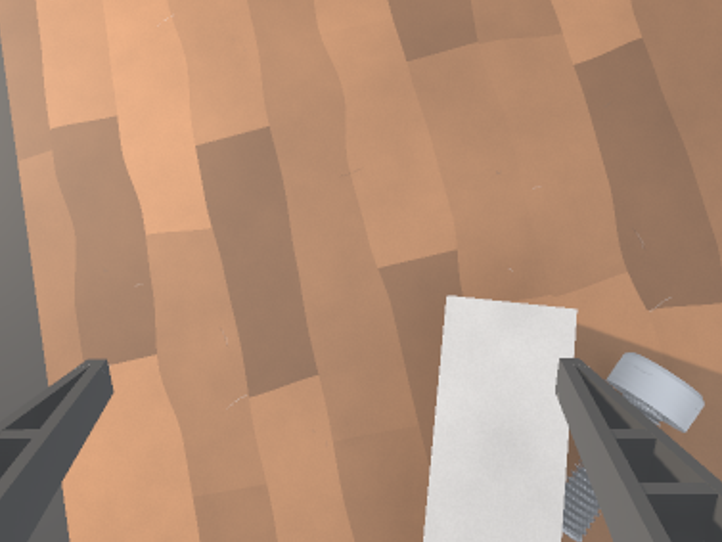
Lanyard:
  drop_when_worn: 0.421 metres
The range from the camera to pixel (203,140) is 0.272 metres.
